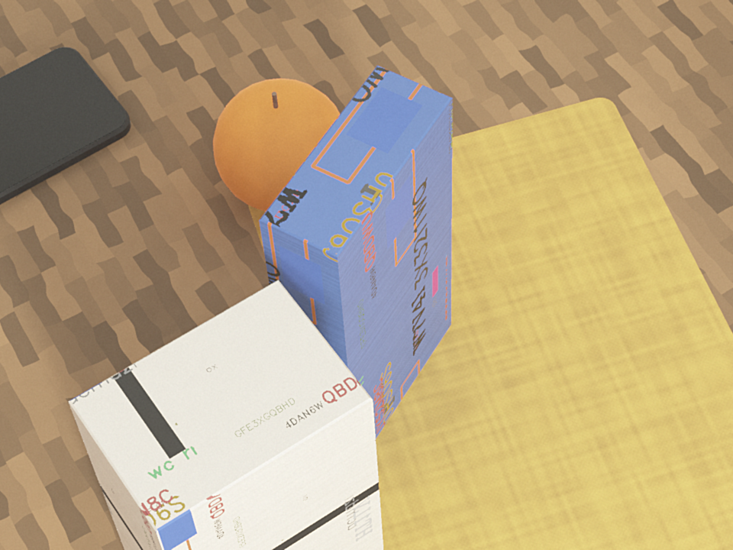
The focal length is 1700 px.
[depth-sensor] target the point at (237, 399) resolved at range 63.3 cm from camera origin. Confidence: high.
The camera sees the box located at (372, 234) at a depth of 68.2 cm.
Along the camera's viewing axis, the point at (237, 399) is 63.3 cm out.
